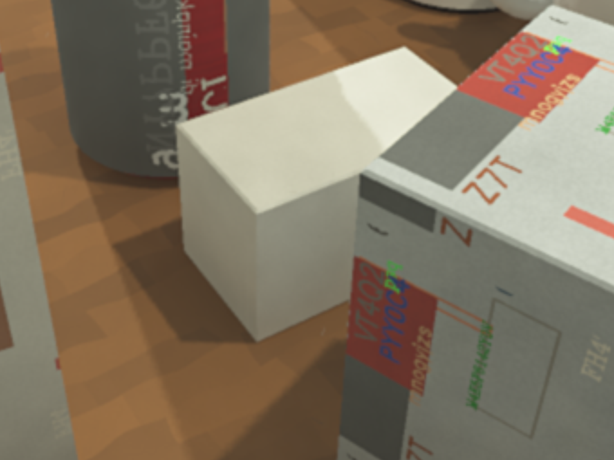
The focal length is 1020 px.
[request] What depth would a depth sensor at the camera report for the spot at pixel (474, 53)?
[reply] About 42.9 cm.
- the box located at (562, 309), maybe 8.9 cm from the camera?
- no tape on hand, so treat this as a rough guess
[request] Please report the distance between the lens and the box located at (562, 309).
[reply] About 17.2 cm.
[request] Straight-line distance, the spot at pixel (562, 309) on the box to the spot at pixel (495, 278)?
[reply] About 1.3 cm.
